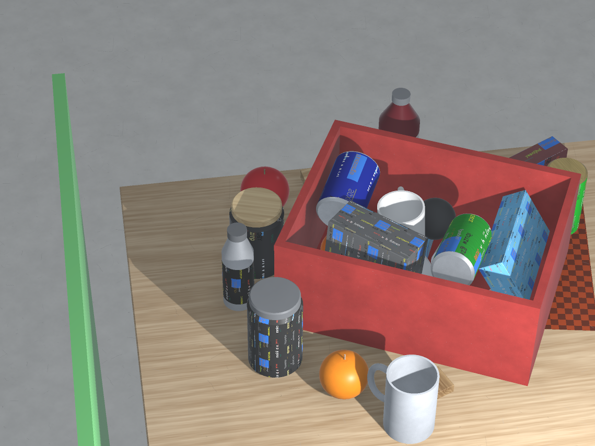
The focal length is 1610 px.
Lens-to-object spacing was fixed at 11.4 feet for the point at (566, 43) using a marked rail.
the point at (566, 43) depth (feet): 11.4
